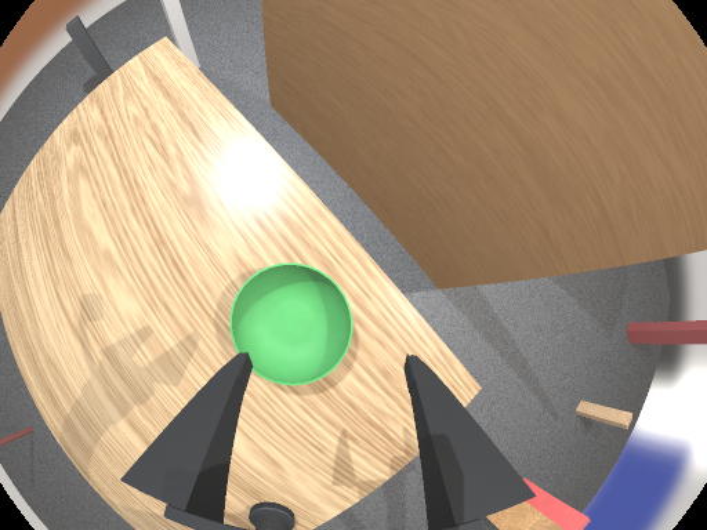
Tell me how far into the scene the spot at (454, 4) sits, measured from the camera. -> about 25.4 cm
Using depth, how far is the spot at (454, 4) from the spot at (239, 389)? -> about 57.4 cm
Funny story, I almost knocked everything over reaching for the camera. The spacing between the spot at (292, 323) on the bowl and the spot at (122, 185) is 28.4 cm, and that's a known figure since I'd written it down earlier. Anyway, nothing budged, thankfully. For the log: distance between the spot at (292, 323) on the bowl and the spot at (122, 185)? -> 28.4 cm
